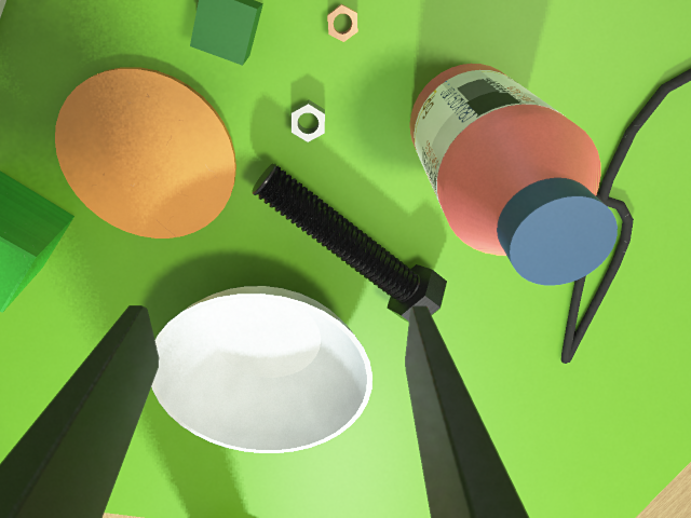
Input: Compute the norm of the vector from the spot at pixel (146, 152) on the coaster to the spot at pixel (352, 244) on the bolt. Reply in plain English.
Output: About 11.6 centimeters.
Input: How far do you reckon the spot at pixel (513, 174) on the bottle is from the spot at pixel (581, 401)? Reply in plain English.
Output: ~26.9 centimeters
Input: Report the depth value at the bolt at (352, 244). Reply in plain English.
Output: 25.5 centimeters, roughly.
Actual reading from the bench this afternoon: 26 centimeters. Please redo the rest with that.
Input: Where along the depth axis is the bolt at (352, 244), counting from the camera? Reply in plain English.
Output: The depth is 26 centimeters.
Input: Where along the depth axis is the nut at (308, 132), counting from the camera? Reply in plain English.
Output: The camera is 24.5 centimeters from the nut at (308, 132).
